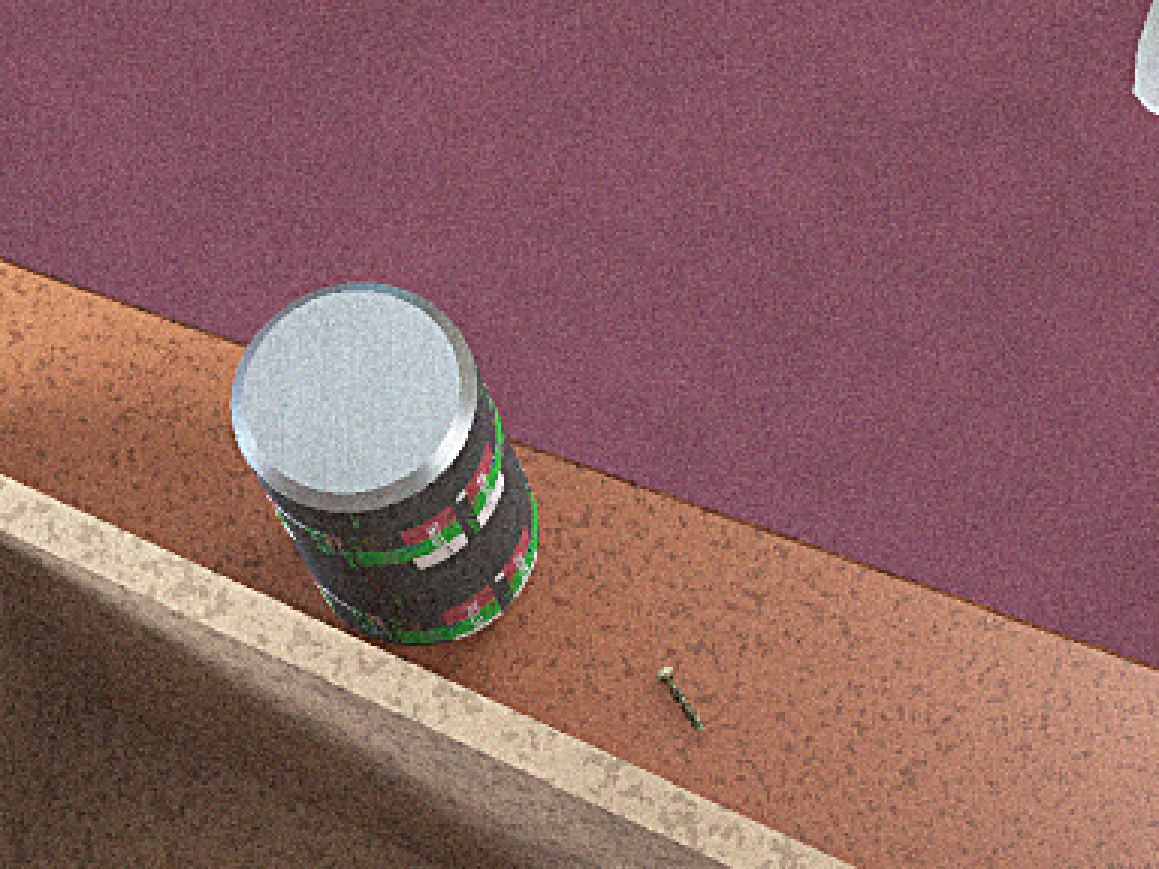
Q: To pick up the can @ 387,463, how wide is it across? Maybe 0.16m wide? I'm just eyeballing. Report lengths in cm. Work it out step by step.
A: Distance ≈ 169.9 cm
Opposite edges: (283, 517), (496, 411)
Size in the image = √((496 - 283)² + (517 - 411)²) = 238 px
Focal length ≈ 6340 px
Physical size = distance × size in the image / focal length = 169.9 × 238 / 6340 = 6.4 cm
